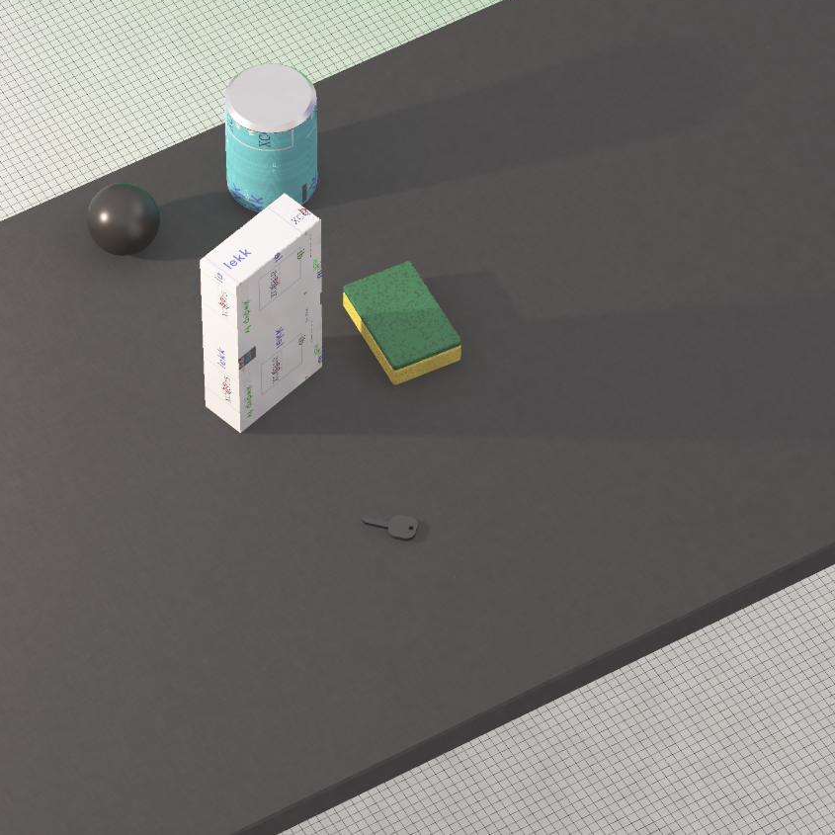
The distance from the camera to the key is 14.1 ft.
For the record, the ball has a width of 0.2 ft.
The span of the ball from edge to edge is 0.2 ft.
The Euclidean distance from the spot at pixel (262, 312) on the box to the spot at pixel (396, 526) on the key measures 0.7 ft.
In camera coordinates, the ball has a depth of 15.2 ft.
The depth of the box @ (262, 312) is 14.7 ft.
